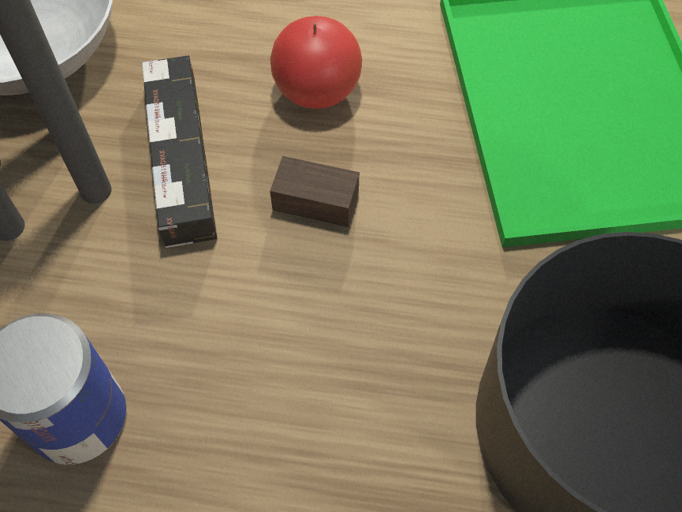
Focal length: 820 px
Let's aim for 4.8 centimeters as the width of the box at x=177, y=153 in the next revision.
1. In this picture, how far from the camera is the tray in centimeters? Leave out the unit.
75.8
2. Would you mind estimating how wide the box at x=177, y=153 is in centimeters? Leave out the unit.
4.5
